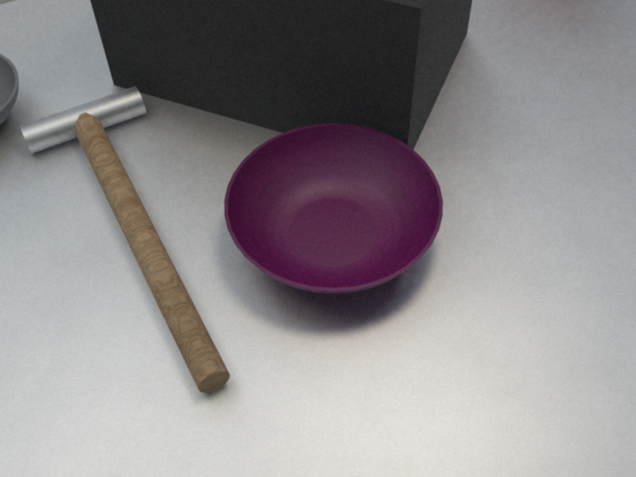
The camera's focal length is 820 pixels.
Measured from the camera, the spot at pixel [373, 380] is 23.9 in away.
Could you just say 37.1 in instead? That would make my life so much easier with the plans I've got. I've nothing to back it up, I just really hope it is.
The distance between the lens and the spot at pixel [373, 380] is 23.9 in.
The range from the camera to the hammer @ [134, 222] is 26.3 in.
